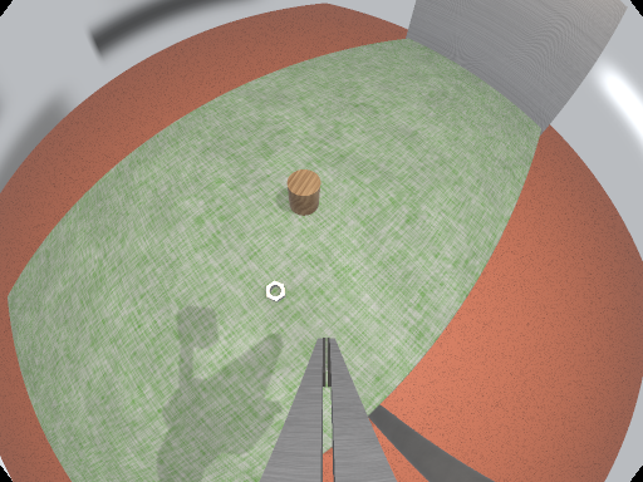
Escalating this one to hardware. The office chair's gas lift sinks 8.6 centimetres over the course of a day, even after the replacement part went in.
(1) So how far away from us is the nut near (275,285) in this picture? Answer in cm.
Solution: 25.5 centimetres.
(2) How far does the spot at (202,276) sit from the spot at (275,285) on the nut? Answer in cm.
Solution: 9 centimetres.
